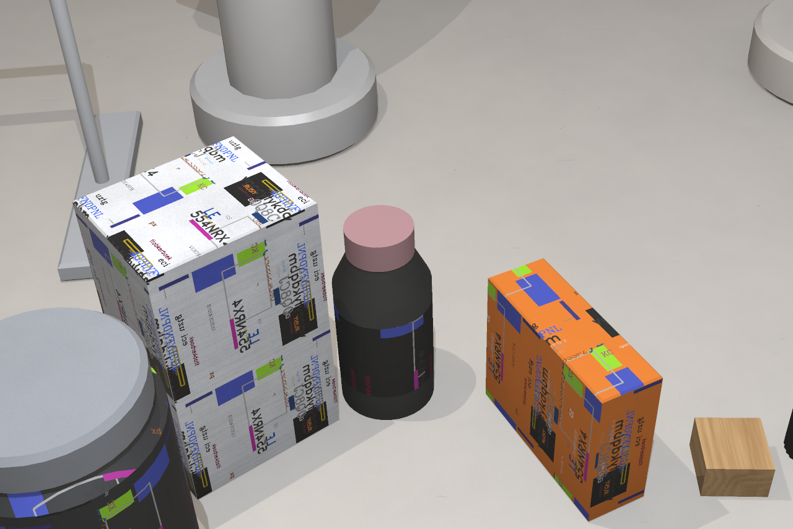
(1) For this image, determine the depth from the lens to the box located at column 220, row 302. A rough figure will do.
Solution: It's 42 cm away.
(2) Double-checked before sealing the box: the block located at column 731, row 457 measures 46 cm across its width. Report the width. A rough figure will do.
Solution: About 3 cm, going by the photo. Is 46 cm a typo?
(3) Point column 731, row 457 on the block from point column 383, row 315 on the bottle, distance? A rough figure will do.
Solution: Around 16 cm, point to point.
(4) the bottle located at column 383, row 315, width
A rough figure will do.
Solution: The bottle located at column 383, row 315: about 4 cm.
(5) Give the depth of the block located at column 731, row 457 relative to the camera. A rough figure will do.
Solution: That's 45 cm.
